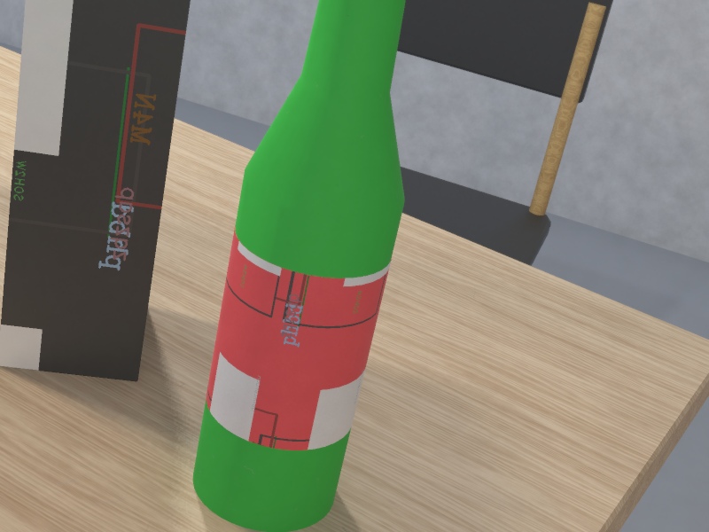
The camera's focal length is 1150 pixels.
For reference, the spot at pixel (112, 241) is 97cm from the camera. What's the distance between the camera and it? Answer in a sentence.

The depth of the spot at pixel (112, 241) is 97cm.

